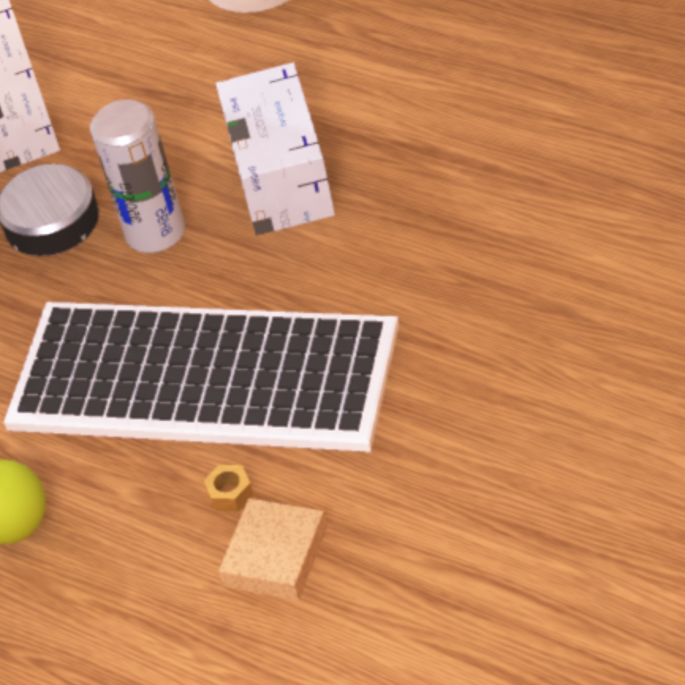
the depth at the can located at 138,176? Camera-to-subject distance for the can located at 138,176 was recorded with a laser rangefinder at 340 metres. That 340 metres doesn't fit this picture. I'd estimate 1.75 metres.
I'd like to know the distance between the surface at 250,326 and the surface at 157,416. About 0.11 metres.
